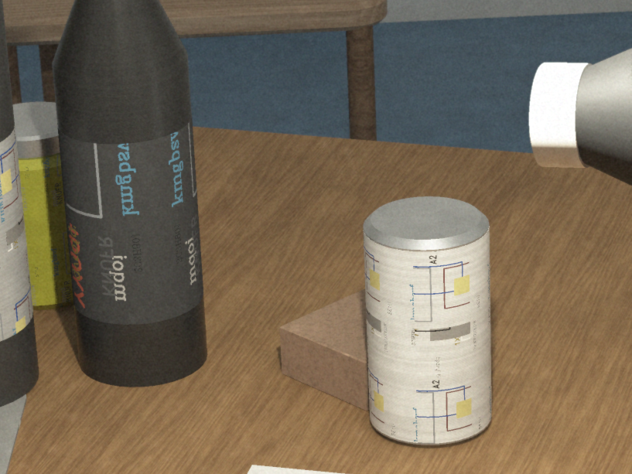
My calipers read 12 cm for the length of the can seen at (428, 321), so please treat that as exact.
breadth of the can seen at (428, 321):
6 cm
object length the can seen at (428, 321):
12 cm
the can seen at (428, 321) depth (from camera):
109 cm
